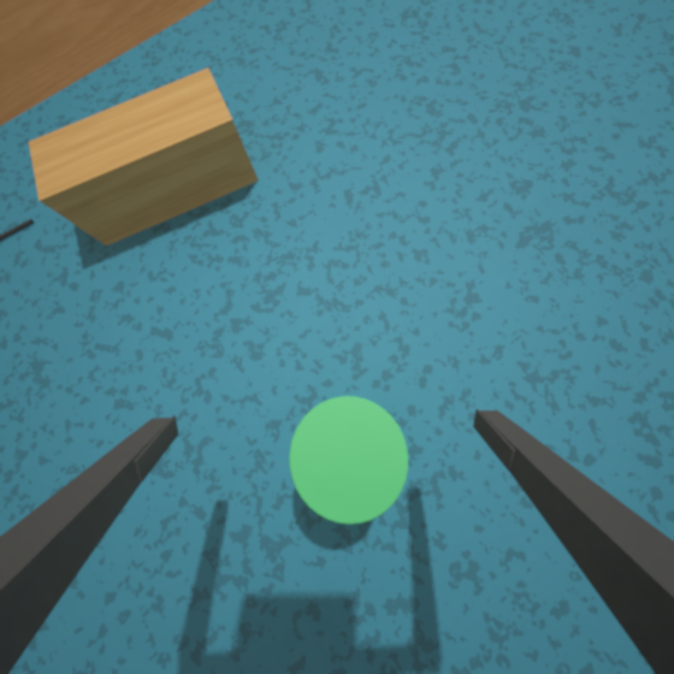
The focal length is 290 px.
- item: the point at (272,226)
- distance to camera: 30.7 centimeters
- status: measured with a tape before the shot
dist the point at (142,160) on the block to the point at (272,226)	12.1 centimeters.
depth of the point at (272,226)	30.7 centimeters.
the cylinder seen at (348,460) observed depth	15.9 centimeters.
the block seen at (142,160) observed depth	25.7 centimeters.
